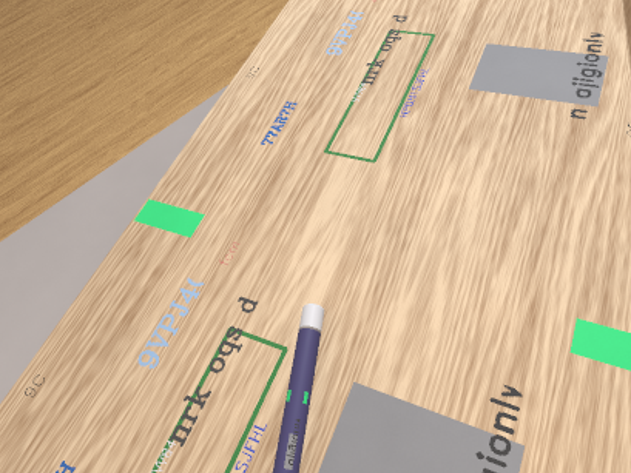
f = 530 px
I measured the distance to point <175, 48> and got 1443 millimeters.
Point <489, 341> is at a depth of 219 millimeters.
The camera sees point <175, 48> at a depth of 1443 millimeters.
